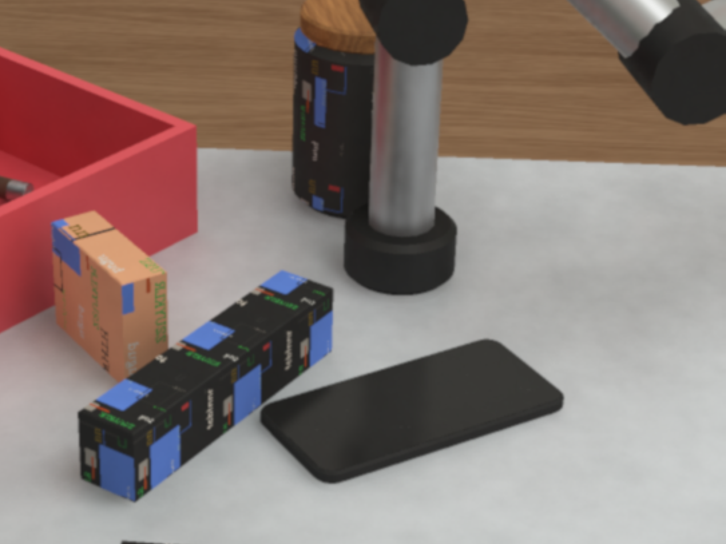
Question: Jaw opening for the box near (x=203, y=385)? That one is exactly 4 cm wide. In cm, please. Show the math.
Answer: Physical size = 4.0 cm (as stated)
No estimate is needed, so the answer is 4.0 cm.
